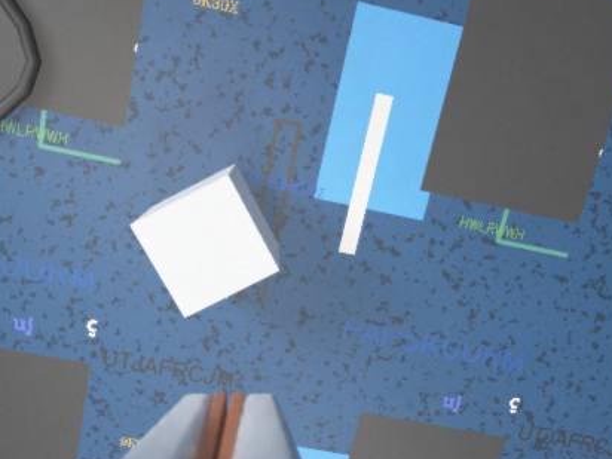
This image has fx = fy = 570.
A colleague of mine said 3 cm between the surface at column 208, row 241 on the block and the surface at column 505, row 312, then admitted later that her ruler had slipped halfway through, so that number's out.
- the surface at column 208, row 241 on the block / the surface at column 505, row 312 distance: 11 cm.
